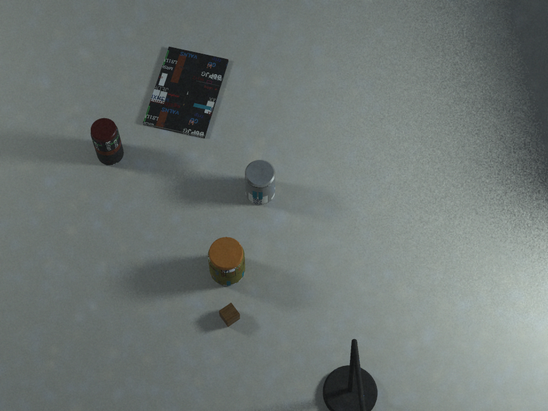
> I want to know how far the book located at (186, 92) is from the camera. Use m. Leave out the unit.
2.73
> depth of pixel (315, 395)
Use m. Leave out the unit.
2.41
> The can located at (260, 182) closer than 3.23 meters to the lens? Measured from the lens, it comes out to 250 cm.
yes
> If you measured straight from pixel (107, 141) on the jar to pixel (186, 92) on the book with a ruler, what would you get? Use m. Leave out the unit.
0.29
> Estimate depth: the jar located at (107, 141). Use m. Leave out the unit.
2.53
